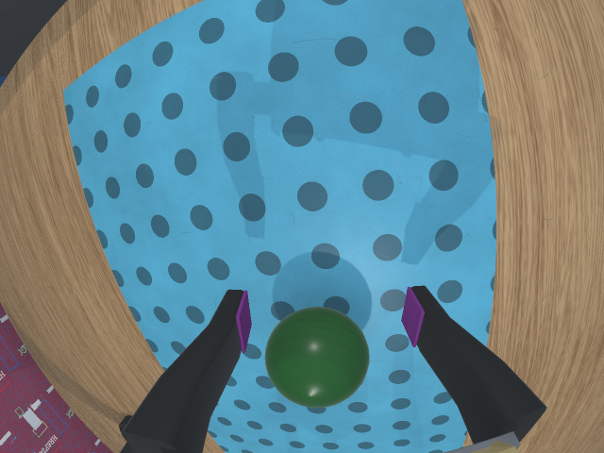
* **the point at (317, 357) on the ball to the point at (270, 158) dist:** 10 centimeters
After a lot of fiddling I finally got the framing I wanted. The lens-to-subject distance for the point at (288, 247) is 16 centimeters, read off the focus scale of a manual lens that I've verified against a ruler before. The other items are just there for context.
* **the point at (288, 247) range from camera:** 16 centimeters
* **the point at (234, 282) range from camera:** 18 centimeters
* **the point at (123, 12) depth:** 13 centimeters
